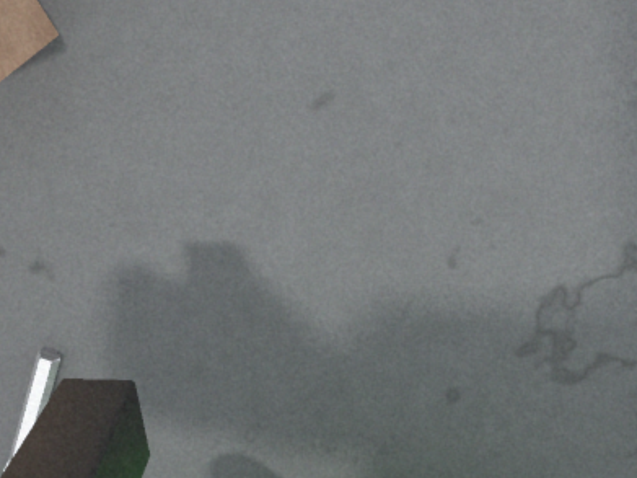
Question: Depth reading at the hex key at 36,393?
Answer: It's about 178 millimeters away.

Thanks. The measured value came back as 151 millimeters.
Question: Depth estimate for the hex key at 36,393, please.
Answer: You said it's 151 millimeters.

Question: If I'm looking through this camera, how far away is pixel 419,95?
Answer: It's 119 millimeters away.

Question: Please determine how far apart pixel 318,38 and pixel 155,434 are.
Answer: 76 millimeters

